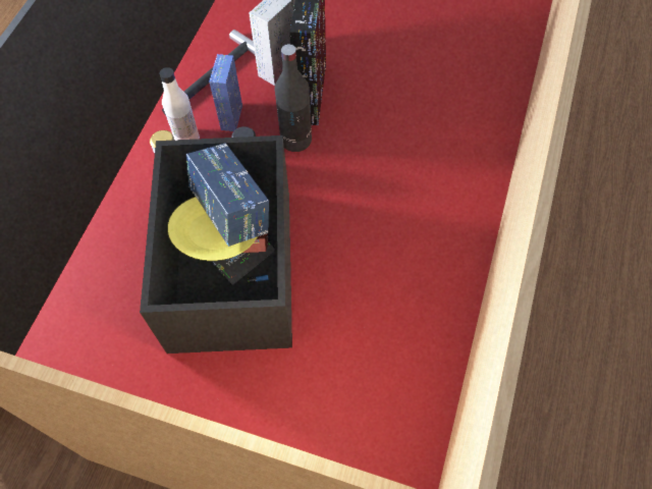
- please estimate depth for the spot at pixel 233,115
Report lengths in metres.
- approximately 1.63 m
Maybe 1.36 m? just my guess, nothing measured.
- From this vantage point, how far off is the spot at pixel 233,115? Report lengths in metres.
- approximately 1.63 m
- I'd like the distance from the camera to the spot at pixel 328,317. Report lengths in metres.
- approximately 1.44 m
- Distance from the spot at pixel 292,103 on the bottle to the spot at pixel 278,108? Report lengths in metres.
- approximately 0.05 m
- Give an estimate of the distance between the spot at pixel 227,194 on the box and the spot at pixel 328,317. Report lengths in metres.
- approximately 0.35 m
